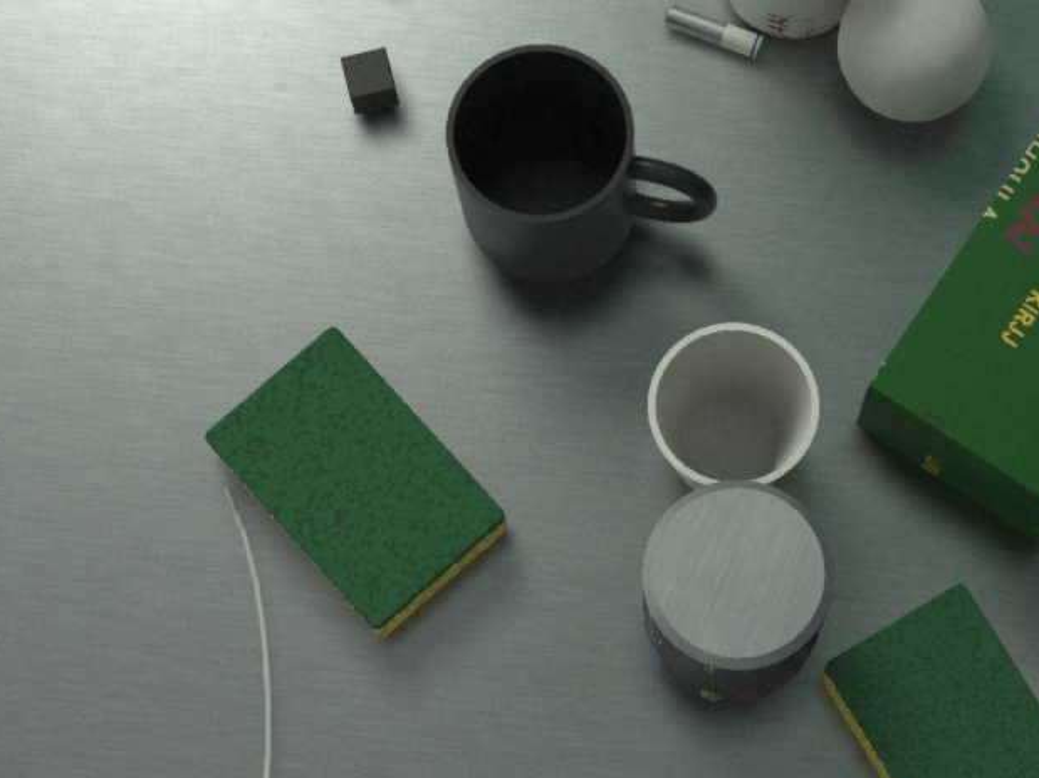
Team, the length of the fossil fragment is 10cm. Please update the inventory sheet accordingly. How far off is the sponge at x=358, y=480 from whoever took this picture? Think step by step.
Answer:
True size ≈ 11.5 cm
Endpoints: (268, 379), (447, 581)
Apparent size = sqrt((447 - 268)^2 + (581 - 379)^2) = 270 px
Focal length ≈ 2580 px
Depth = focal length * true size / apparent size = 2580 * 11.5 / 270 = 109.9 cm
